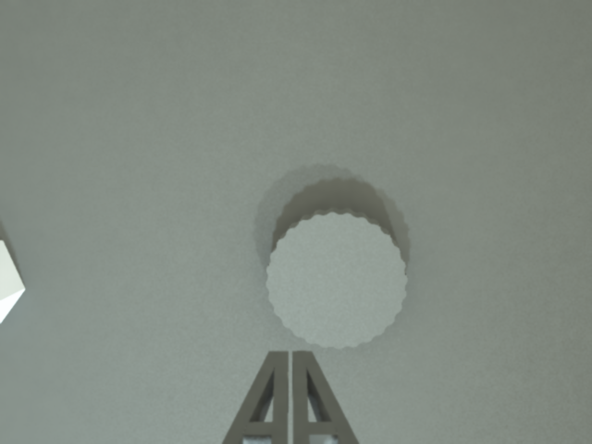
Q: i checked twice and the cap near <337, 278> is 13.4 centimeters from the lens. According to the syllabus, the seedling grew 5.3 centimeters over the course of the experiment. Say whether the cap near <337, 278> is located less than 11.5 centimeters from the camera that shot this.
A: no
